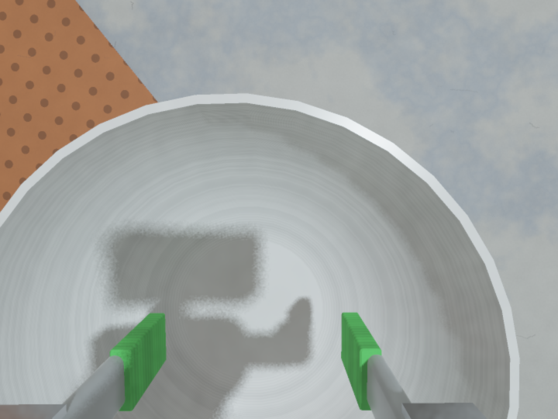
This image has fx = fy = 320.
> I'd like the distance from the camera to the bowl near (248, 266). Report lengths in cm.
It's roughly 17.6 centimetres from the lens.
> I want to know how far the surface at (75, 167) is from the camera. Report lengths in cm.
Close to 11.4 centimetres.
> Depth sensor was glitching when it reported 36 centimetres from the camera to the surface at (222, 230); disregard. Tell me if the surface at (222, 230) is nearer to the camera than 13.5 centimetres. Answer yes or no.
no
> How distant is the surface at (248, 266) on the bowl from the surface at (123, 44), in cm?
Somewhere around 14.1 centimetres.
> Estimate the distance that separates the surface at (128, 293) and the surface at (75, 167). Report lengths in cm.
Roughly 7.9 centimetres in a straight line.
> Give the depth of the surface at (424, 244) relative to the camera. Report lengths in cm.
Around 12.9 centimetres.
